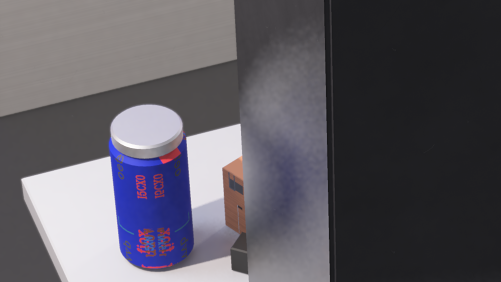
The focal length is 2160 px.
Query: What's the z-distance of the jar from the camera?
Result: 1.98 metres
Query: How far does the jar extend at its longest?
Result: 0.16 metres
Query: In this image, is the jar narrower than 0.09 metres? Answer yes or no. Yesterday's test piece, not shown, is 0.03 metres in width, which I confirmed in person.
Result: Yes
